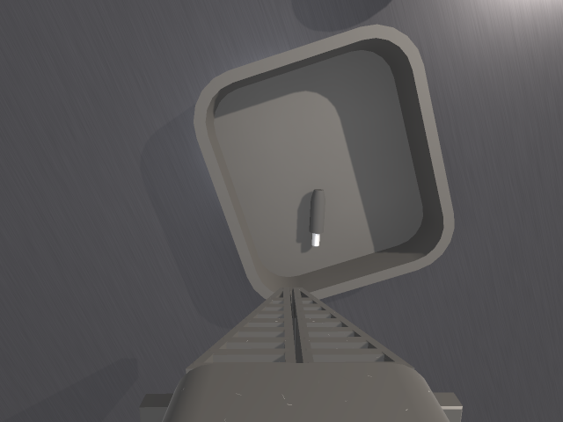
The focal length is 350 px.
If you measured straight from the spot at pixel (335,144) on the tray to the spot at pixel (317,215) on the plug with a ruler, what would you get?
Roughly 52 millimetres.
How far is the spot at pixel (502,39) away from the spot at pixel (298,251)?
Roughly 202 millimetres.
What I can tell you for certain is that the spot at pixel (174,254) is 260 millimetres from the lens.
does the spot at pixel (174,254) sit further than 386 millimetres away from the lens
Nope.
